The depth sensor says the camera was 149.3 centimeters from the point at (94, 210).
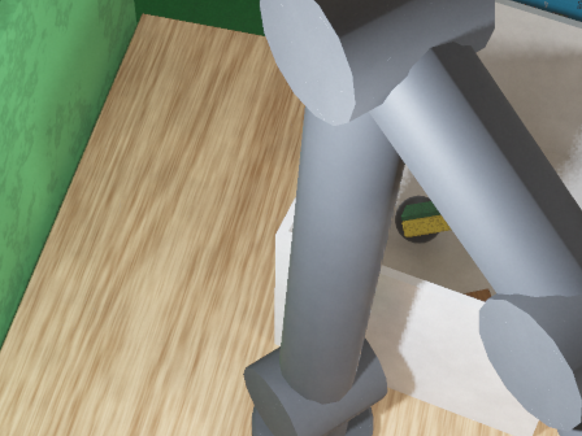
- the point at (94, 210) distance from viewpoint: 149.3 centimeters
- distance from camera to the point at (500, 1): 139.7 centimeters
